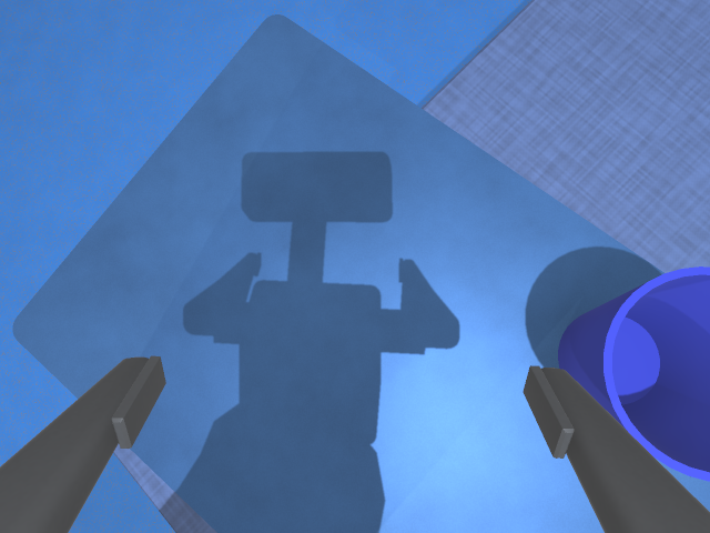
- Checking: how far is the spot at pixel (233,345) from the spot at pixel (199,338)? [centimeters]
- 2.1 centimetres
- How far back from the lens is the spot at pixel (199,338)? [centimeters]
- 25.8 centimetres
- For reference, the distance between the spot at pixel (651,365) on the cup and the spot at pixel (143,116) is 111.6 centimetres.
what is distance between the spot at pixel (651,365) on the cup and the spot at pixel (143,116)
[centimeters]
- 111.6 centimetres
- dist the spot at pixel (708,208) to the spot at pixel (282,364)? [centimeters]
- 26.1 centimetres
